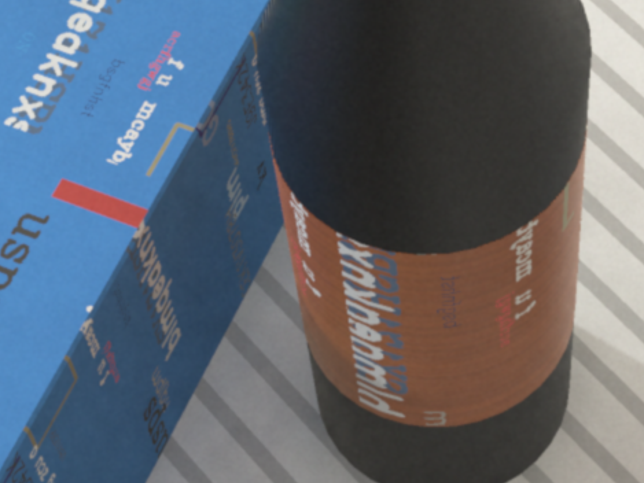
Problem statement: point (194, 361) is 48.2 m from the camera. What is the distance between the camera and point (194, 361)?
Roughly 48.2 centimetres. The 48.2 m figure must have the wrong number or unit.
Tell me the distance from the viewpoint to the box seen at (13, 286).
About 41.6 centimetres.
